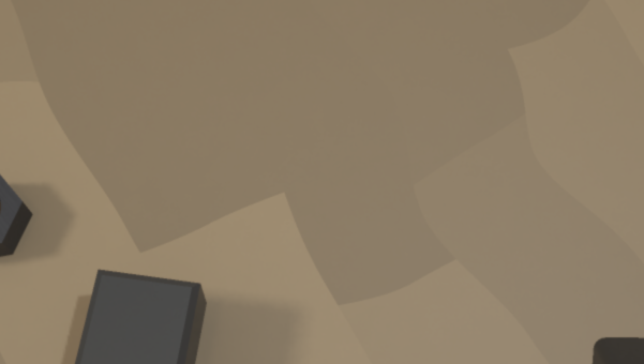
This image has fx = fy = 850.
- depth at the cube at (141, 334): 16 centimetres
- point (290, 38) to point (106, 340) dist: 8 centimetres
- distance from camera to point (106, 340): 16 centimetres
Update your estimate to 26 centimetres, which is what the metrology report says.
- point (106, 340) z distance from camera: 26 centimetres
